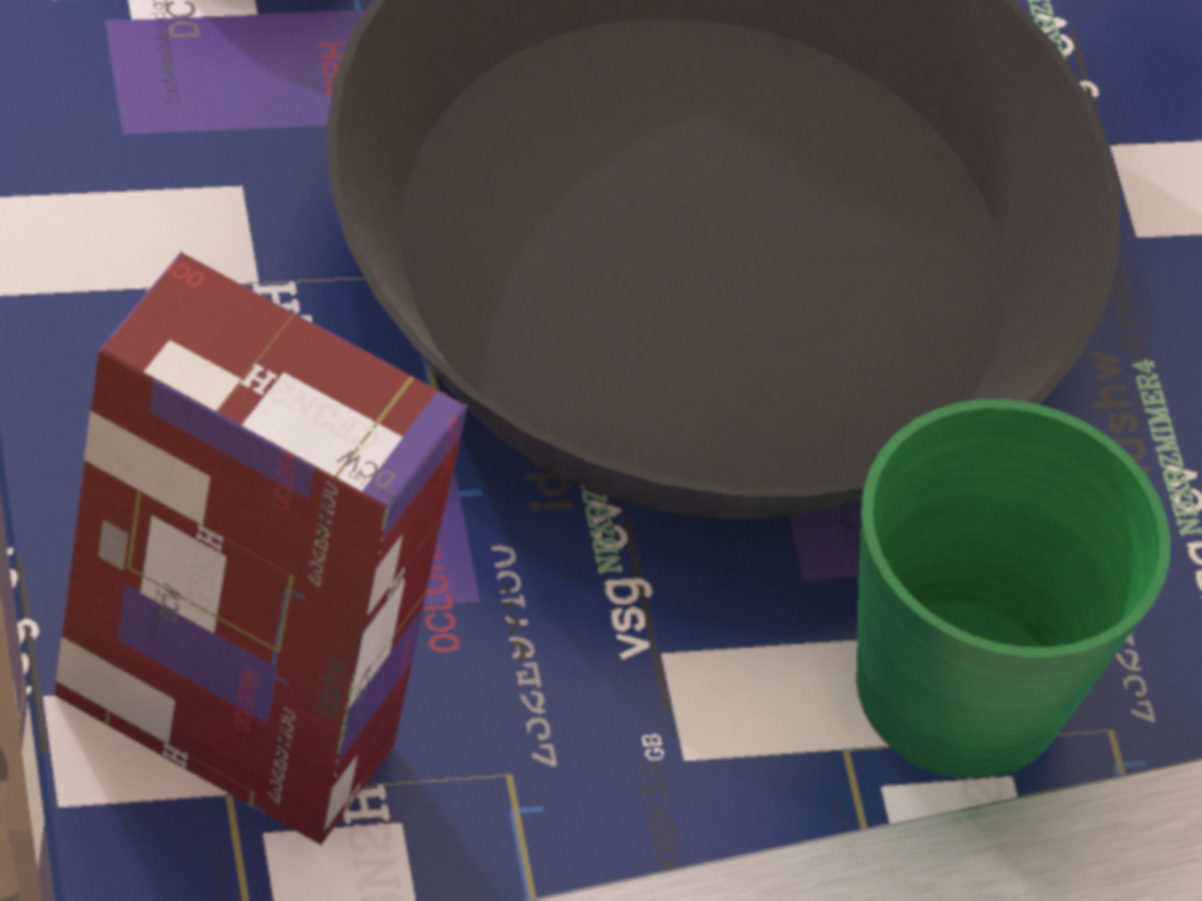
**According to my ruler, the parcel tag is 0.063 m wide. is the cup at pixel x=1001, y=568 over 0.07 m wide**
yep

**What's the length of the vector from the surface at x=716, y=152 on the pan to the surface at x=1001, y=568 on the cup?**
0.18 m

